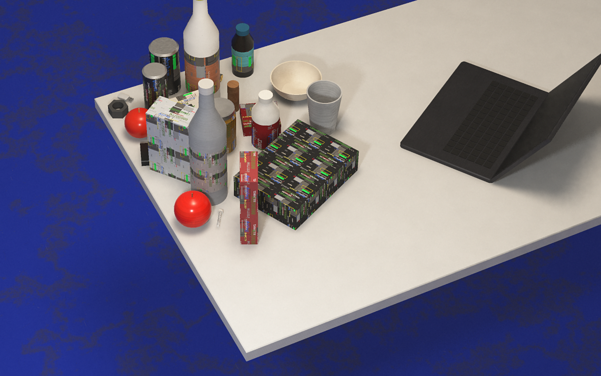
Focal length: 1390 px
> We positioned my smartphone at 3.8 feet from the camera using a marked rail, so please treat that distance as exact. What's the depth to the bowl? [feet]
10.3 feet.
